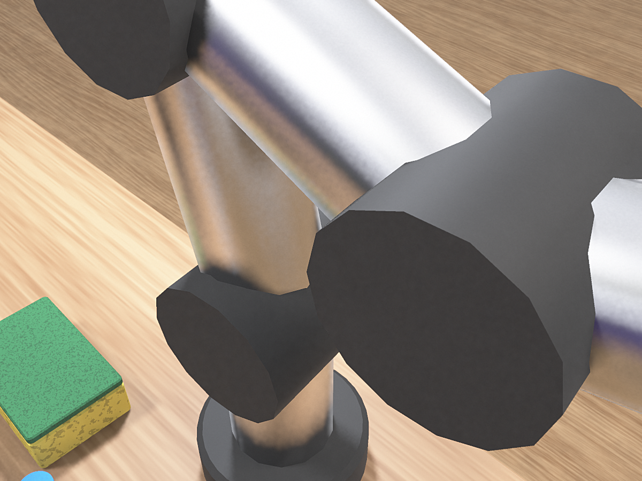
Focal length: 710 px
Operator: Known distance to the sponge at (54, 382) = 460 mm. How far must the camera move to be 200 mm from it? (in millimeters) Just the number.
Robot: 260
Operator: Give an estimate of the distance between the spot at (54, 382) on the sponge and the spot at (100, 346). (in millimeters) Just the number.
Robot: 69
